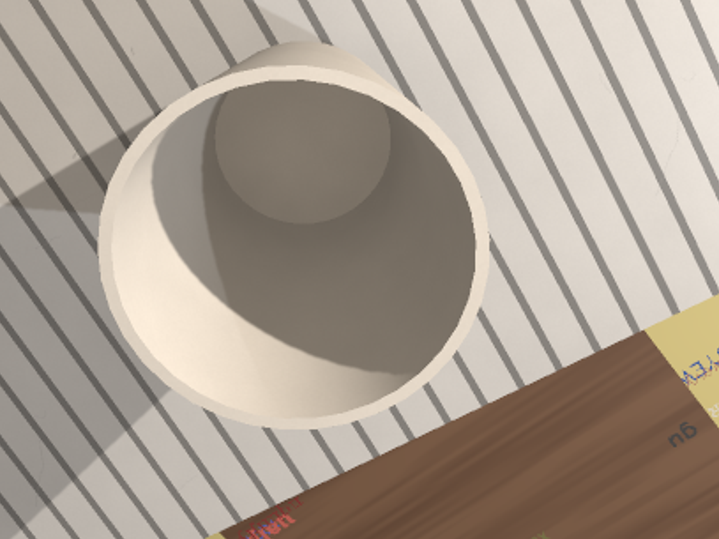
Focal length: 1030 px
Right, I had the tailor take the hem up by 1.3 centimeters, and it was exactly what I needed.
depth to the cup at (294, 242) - 31.4 centimeters
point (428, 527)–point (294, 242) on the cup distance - 12.7 centimeters
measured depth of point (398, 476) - 36.8 centimeters
